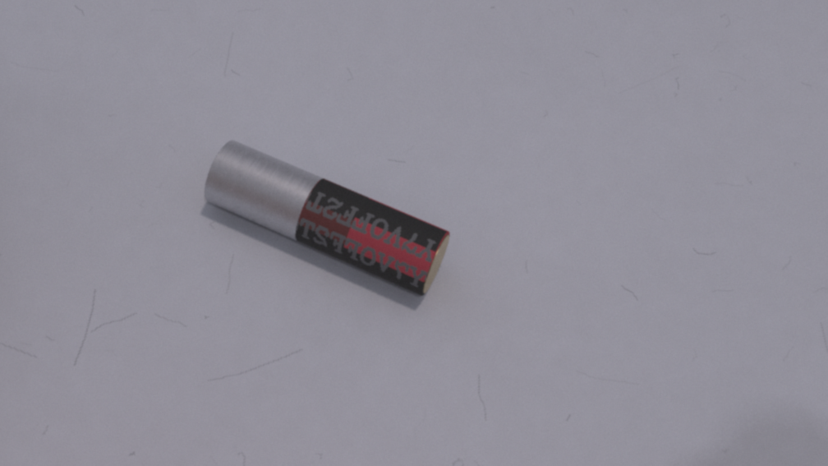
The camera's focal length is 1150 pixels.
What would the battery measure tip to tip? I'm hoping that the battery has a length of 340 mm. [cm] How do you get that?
Distance from the camera ≈ 30.0 cm
Endpoints: (210, 167), (440, 265)
Span in the image = √((440 − 210)² + (265 − 167)²) = 250 px
True span = distance from the camera × span in the image ÷ focal length = 30.0 × 250 ÷ 1150 = 6.5 cm
